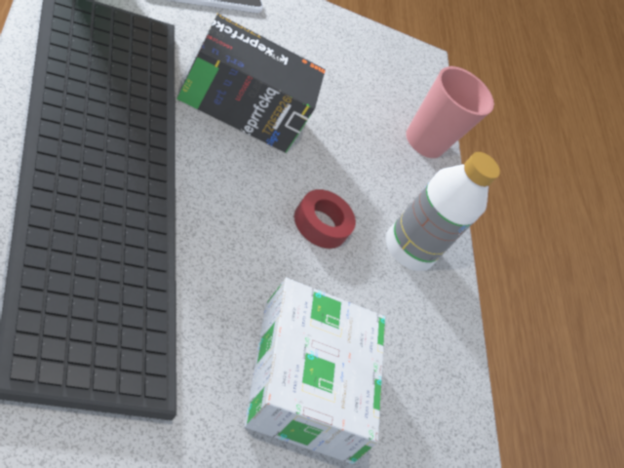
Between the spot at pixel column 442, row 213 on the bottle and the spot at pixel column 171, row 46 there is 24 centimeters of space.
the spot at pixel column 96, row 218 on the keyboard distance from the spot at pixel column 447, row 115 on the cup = 31 centimeters
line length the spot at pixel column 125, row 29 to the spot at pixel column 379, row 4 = 128 centimeters
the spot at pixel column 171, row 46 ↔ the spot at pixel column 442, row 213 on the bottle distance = 24 centimeters
